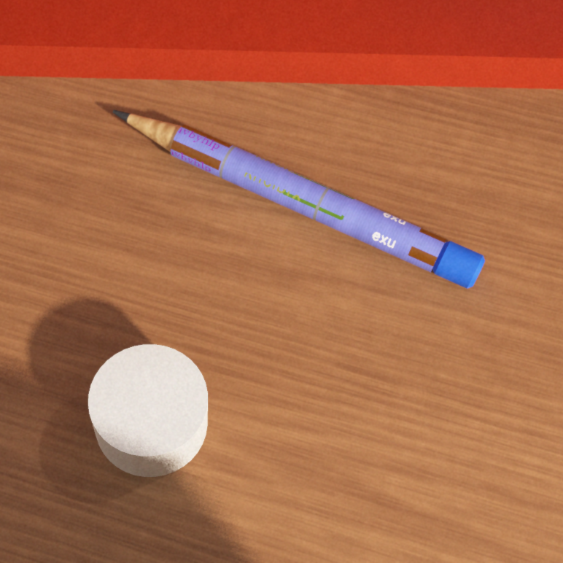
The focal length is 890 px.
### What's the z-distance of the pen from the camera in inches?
Looks like 8.5 inches.

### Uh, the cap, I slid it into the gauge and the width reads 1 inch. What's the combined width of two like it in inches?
That would be 2 inches.

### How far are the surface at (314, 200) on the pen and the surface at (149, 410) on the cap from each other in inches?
It comes to 2.8 inches.

